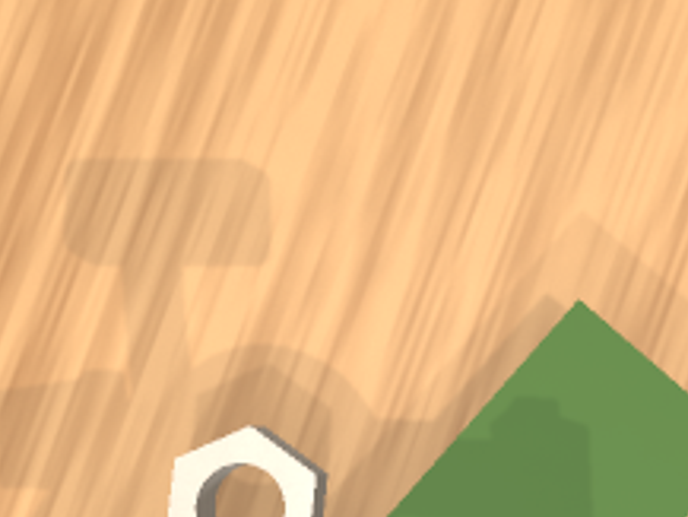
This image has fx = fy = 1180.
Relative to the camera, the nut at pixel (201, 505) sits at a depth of 0.32 m.
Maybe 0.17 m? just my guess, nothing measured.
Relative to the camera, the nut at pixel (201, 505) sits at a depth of 0.32 m.
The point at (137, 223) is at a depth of 0.35 m.
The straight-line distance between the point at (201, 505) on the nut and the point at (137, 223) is 0.09 m.
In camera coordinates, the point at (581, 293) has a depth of 0.33 m.
